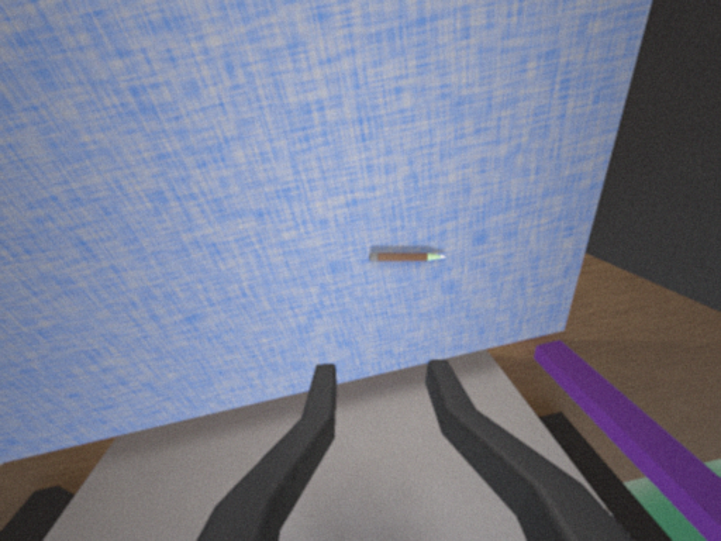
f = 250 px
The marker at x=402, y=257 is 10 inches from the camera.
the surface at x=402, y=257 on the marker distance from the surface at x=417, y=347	6 inches
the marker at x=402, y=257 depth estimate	10 inches
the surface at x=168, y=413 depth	13 inches
